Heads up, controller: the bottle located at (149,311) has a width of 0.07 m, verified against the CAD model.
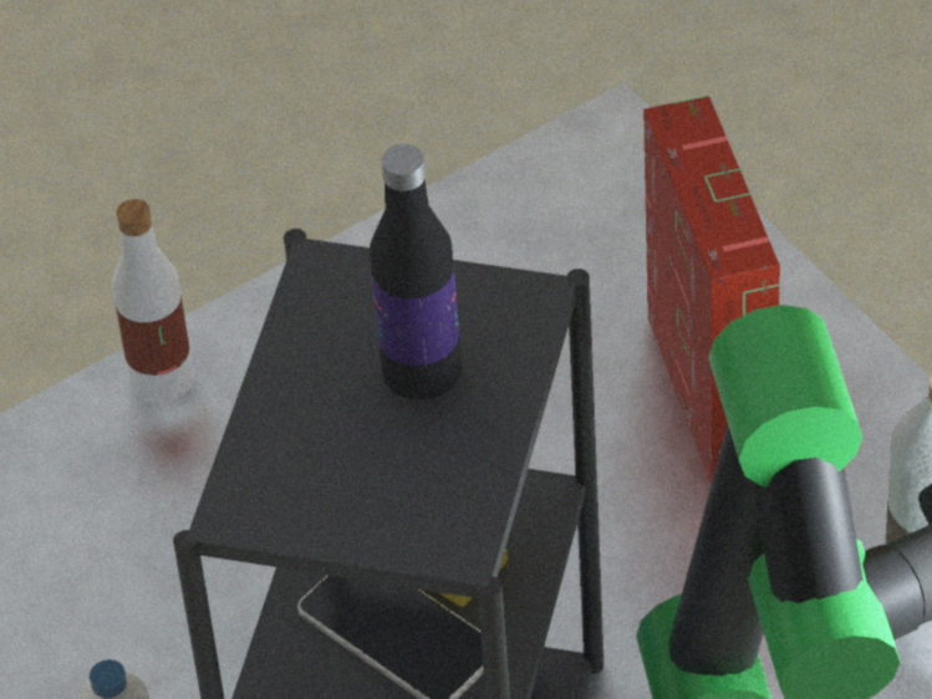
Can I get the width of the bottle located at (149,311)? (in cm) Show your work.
Actual size = 7.0 cm (as stated)
No estimate is needed, so the answer is 7.0 cm.
